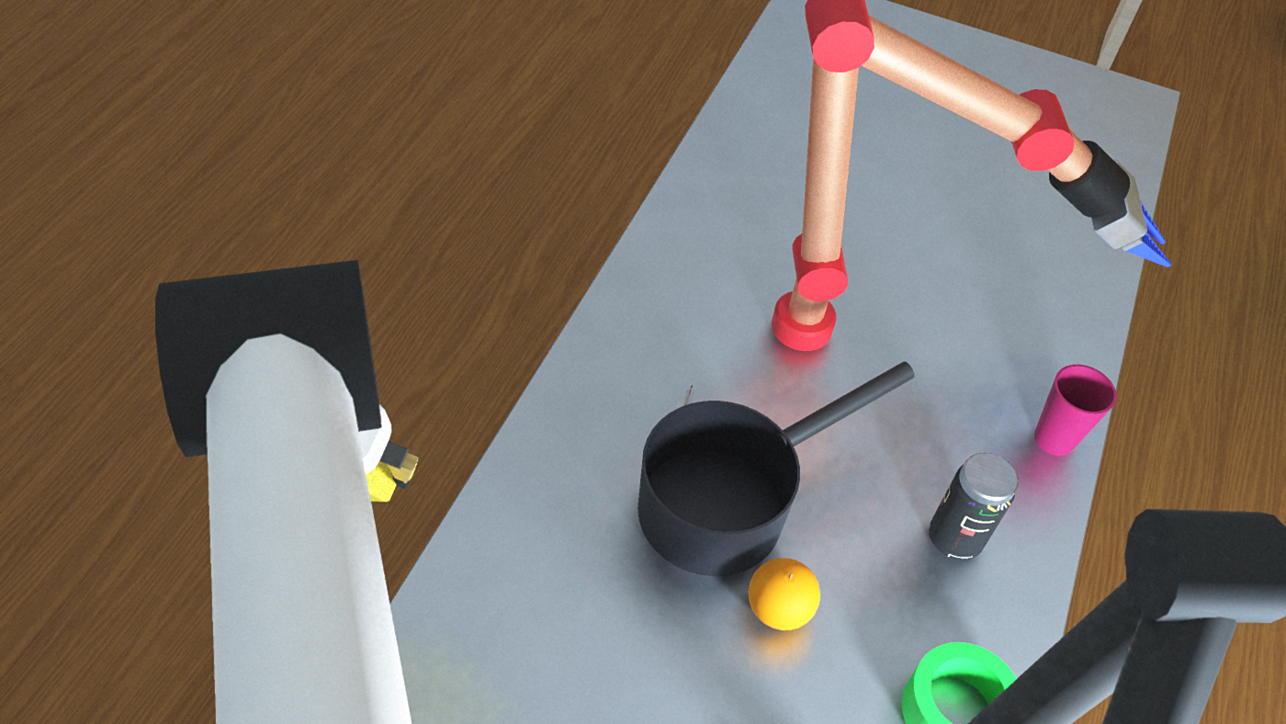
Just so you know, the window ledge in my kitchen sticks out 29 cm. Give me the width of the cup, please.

Roughly 7 cm.

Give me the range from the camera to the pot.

Roughly 137 cm.

